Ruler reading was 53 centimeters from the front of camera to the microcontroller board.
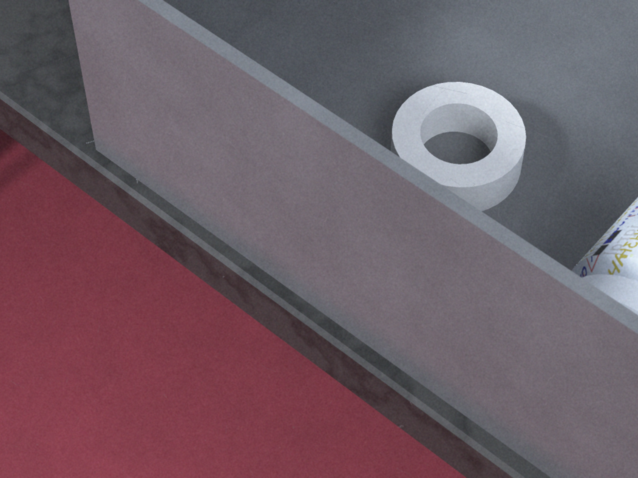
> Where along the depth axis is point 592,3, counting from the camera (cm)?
73.5 centimeters.
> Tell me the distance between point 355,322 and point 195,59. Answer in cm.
12.4 centimeters.
